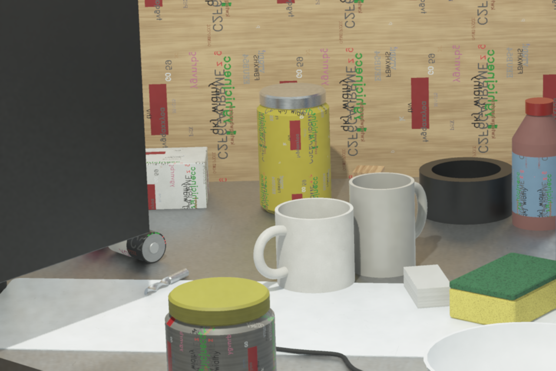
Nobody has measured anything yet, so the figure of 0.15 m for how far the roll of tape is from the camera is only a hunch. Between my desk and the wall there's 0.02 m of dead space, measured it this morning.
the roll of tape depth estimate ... 2.31 m
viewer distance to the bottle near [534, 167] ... 2.27 m
